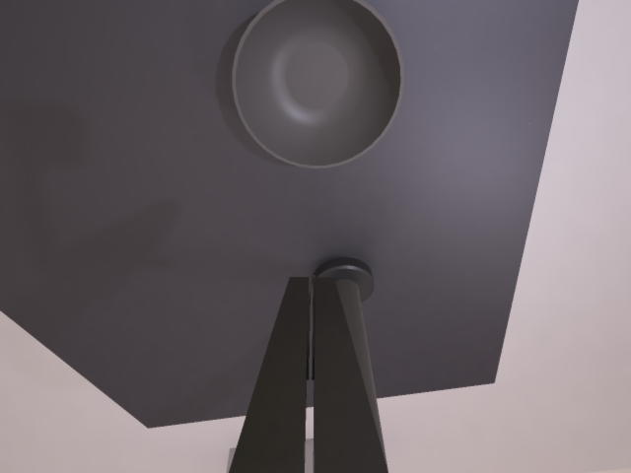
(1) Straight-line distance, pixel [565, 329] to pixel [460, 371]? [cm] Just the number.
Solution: 169.7
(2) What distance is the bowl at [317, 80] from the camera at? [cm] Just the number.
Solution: 33.5
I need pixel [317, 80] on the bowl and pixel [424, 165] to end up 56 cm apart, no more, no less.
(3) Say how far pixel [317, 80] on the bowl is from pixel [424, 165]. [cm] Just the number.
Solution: 15.5
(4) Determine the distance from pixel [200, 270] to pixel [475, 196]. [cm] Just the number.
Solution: 38.1
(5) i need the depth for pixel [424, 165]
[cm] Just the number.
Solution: 40.1
